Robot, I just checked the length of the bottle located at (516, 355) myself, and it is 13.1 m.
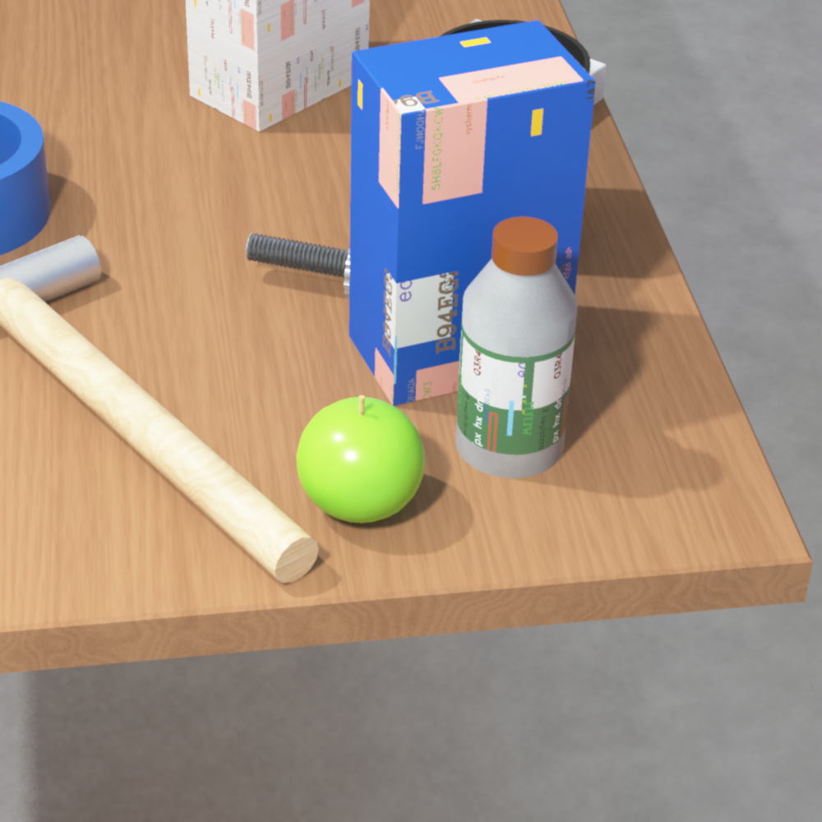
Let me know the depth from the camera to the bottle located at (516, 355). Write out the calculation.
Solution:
13.1 m can't be right, so I'll go by the picture.
Real size ≈ 13.1 cm
Opposite edges: (509, 477), (525, 217)
Apparent size = sqrt((525 - 509)^2 + (477 - 217)^2) = 260 px
Focal length ≈ 2010 px
Depth = focal length * real size / apparent size = 2010 * 13.1 / 260 = 101.3 cm
